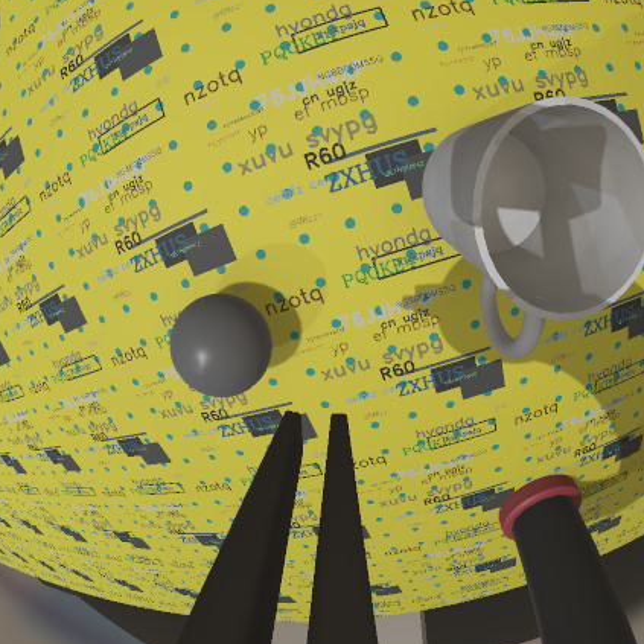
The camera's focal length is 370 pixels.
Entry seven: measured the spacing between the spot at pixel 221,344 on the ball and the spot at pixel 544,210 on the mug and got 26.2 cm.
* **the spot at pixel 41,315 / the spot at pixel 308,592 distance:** 56.9 cm
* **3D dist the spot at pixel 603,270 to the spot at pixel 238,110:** 27.2 cm
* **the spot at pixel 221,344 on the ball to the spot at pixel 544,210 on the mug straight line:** 26.2 cm
